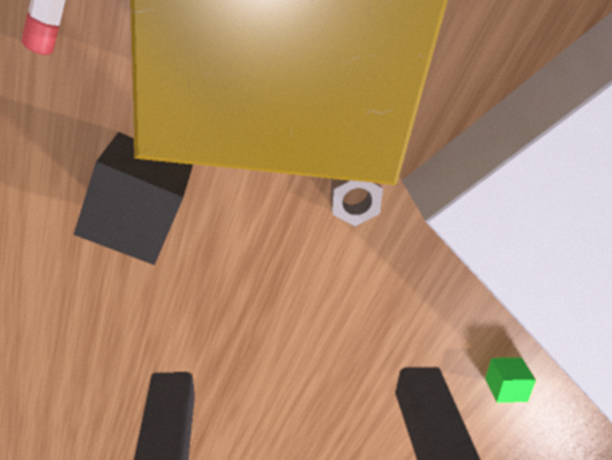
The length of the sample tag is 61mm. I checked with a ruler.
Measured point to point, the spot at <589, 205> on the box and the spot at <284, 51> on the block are 132mm apart.
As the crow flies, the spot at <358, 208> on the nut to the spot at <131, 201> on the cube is 92mm.
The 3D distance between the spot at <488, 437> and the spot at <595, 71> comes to 216mm.
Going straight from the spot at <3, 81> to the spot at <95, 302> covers 104mm.
